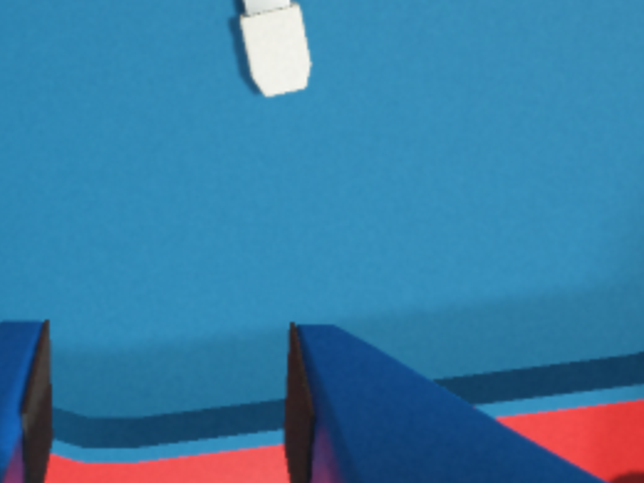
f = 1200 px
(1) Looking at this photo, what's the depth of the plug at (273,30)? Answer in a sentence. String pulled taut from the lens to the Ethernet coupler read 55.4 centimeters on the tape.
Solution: Seen from the camera, the plug at (273,30) lies at a depth of 32.2 centimeters.
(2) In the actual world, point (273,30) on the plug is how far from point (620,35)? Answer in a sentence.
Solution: Taking depth into account, point (273,30) on the plug and point (620,35) are 9.5 centimeters apart.
